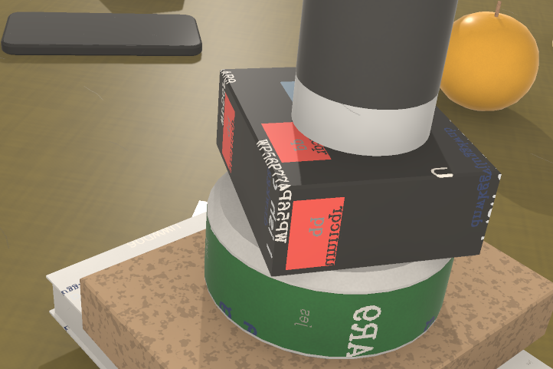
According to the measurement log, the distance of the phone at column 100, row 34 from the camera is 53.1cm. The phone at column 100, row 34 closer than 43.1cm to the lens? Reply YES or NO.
NO.
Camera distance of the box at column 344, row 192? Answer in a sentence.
The camera is 19.6cm from the box at column 344, row 192.
